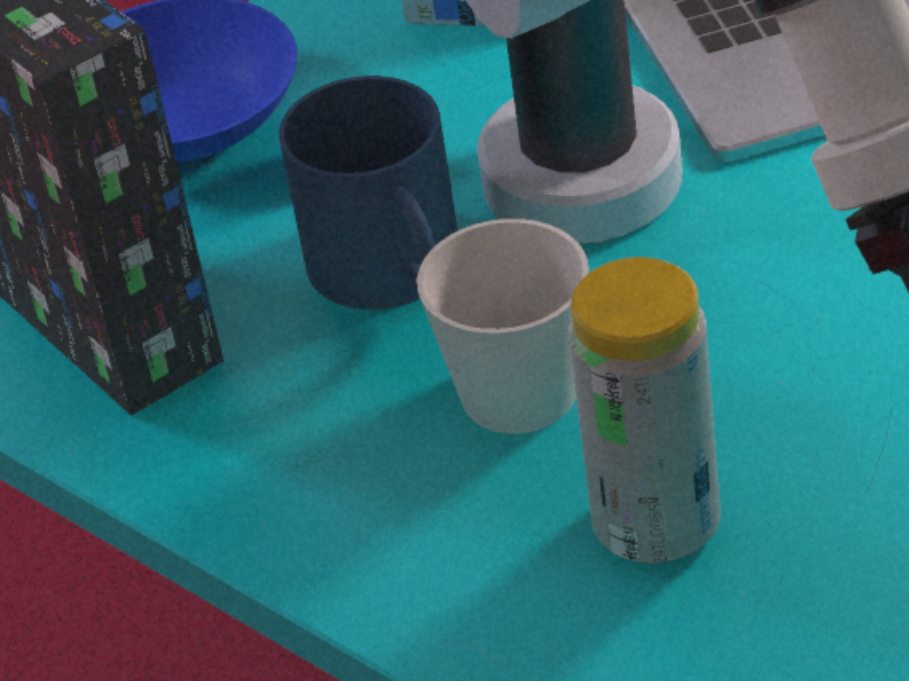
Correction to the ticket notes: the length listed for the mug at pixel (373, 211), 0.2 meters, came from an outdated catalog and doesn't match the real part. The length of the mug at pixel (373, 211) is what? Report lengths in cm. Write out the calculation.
Depth: about 153.8 cm
Edges: (349, 77), (395, 306)
Size in the image = sqrt((395 - 349)^2 + (306 - 77)^2) = 234 px
Focal length: about 2830 px
True size = depth * size in the image / focal length = 153.8 * 234 / 2830 = 12.7 cm
